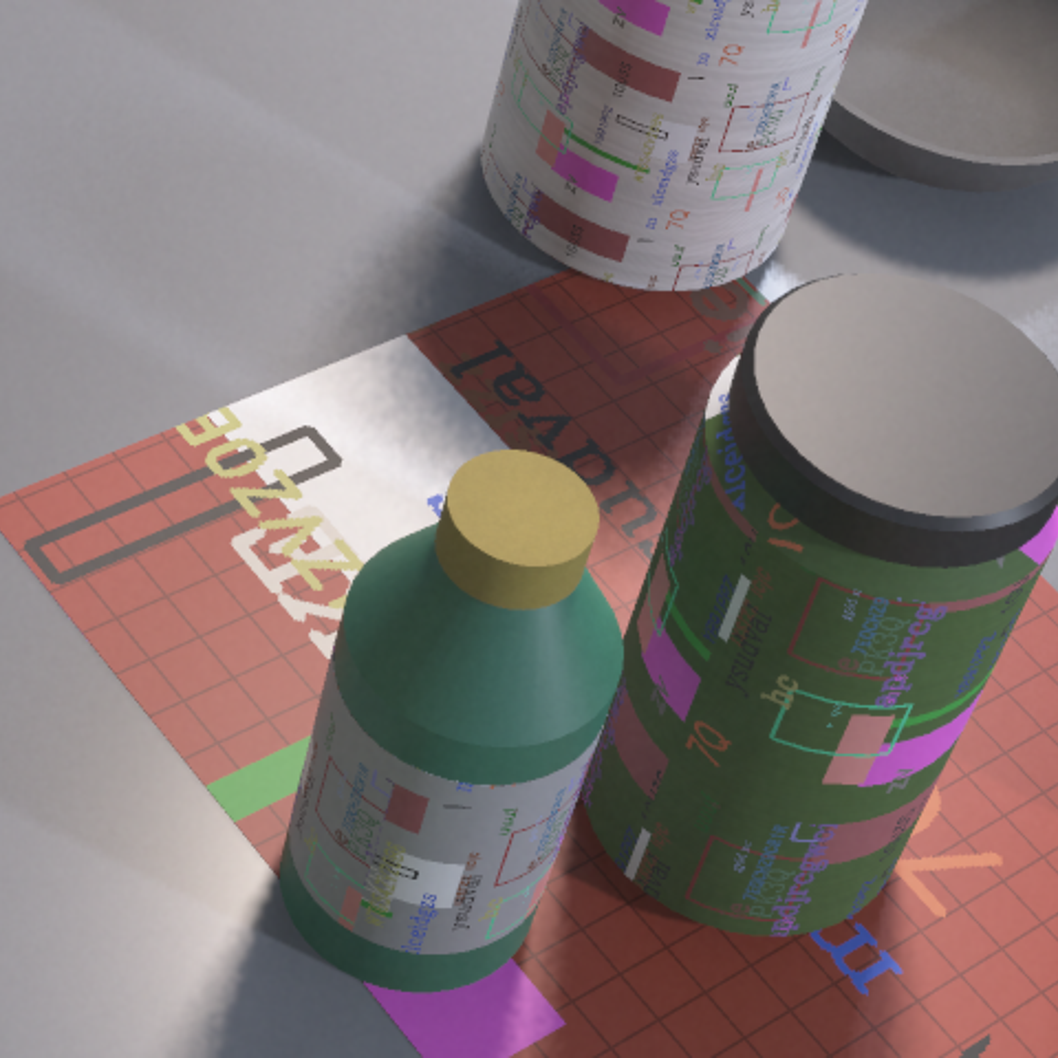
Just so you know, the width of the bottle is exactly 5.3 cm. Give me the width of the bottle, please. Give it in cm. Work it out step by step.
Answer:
True span ~ 5.3 cm (as stated)
Answer: 5.3 cm
